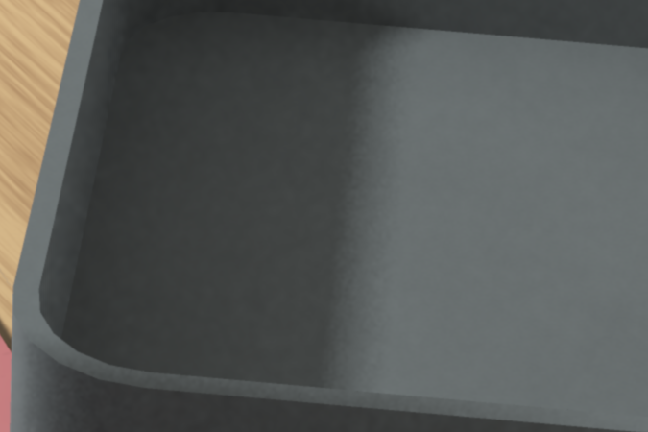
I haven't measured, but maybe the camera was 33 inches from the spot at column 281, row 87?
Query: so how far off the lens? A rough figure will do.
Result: 31 inches
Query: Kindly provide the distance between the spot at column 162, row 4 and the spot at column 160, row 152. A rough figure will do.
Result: 2 inches
